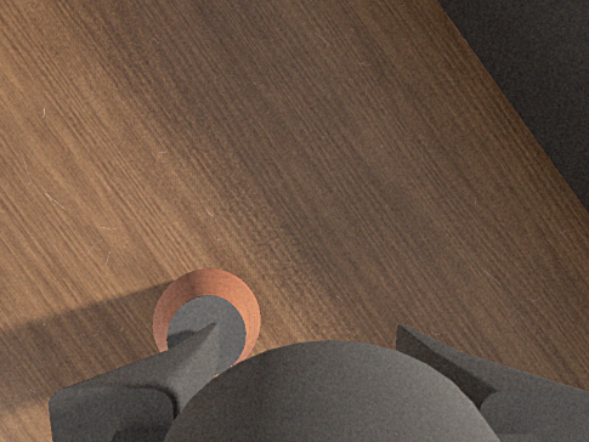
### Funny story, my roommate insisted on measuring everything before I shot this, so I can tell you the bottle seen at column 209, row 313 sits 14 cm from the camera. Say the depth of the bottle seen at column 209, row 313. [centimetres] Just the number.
14

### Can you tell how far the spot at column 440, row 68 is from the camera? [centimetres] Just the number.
34.8

